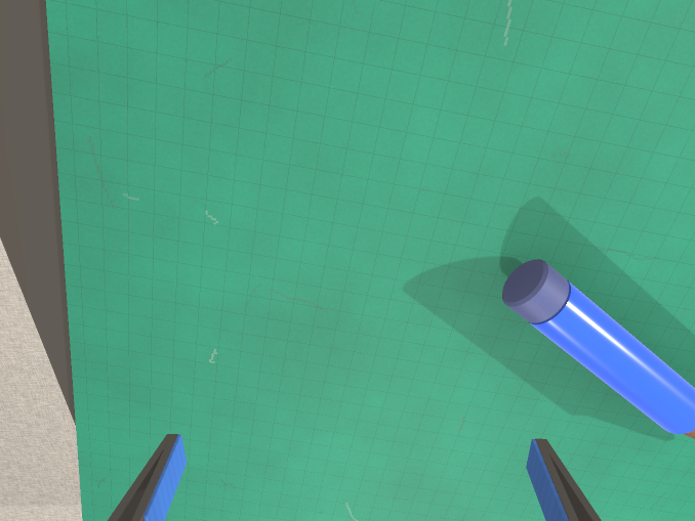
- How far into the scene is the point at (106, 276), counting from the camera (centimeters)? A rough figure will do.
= 18
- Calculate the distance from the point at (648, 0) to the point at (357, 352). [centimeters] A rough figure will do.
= 14
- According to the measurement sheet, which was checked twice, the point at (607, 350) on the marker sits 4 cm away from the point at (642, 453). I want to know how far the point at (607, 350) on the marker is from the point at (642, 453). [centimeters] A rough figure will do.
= 4
